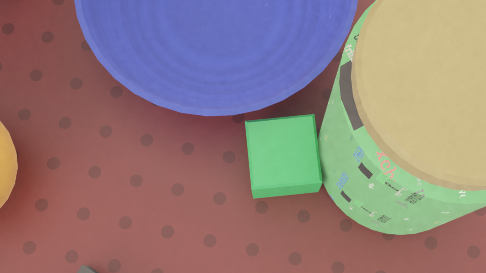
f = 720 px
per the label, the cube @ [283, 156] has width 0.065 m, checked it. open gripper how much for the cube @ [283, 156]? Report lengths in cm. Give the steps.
Actual size ≈ 6.5 cm (from the question)
Answer: 6.5 cm
